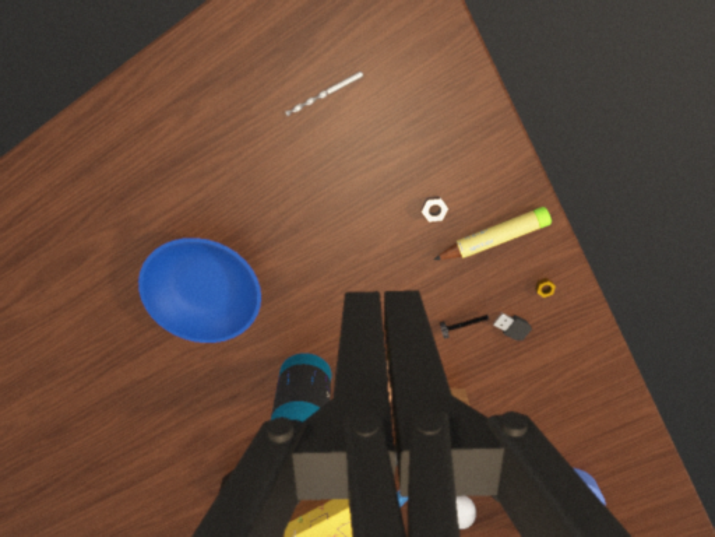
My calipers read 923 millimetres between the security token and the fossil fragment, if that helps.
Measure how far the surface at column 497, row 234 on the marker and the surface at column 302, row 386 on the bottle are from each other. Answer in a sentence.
It's about 191 millimetres.

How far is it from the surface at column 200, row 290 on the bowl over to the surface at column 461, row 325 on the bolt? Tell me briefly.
212 millimetres or so.

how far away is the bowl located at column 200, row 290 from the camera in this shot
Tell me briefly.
Close to 423 millimetres.

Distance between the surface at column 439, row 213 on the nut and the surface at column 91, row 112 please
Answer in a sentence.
They're about 252 millimetres apart.

